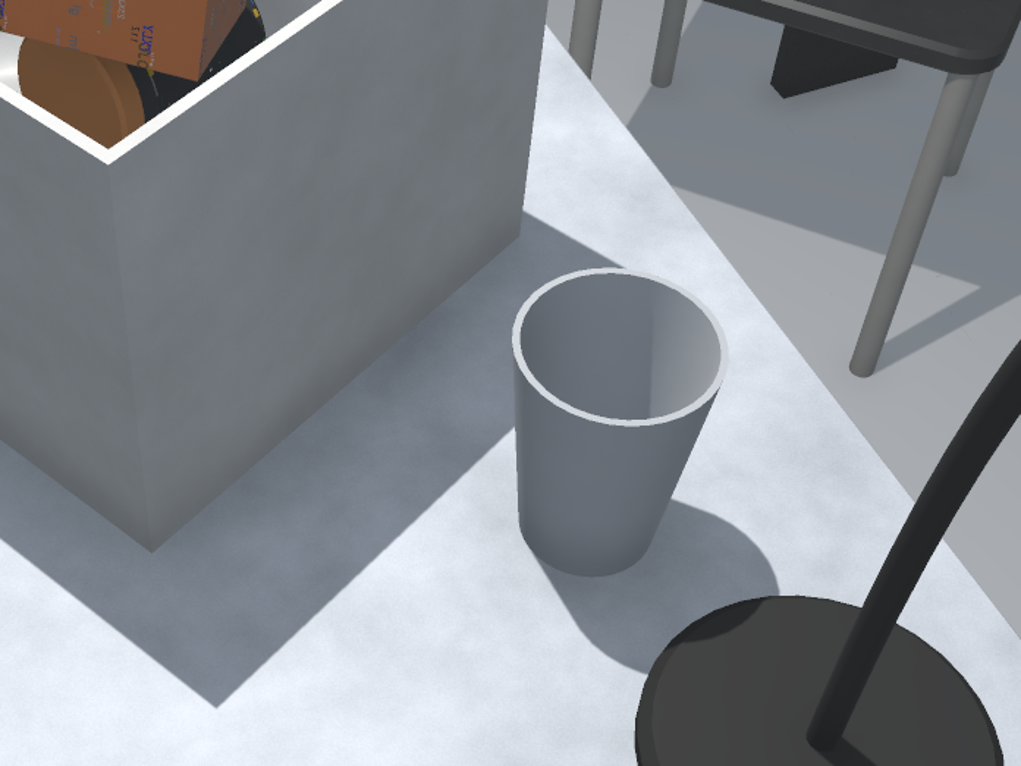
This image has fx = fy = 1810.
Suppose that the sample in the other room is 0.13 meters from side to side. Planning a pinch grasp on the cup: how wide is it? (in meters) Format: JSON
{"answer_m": 0.072}

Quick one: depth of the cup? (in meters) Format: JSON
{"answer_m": 0.757}

